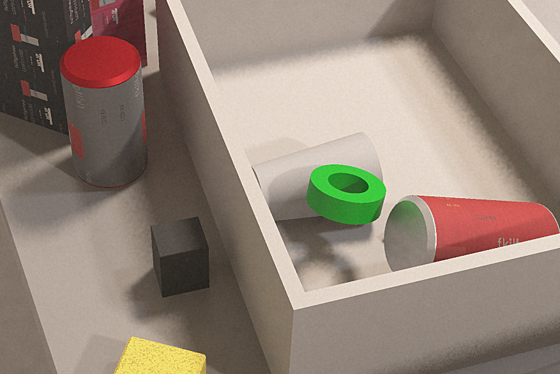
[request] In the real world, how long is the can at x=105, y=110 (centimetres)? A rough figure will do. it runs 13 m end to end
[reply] Roughly 13 cm. The 13 m figure must have the wrong number or unit.
